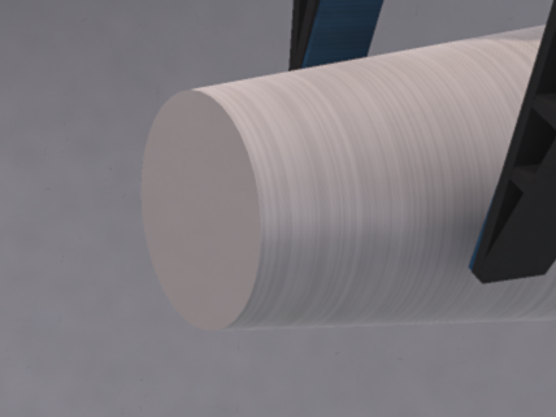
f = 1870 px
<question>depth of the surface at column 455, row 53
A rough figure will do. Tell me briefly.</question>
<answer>40 cm or so.</answer>
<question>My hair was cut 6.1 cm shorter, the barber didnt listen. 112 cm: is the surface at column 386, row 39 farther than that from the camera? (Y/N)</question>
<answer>Y.</answer>
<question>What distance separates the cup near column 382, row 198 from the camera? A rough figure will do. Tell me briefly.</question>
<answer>Somewhere near 37 cm.</answer>
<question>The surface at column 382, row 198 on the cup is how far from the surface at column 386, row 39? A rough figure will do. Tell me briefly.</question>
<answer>Approximately 130 cm.</answer>
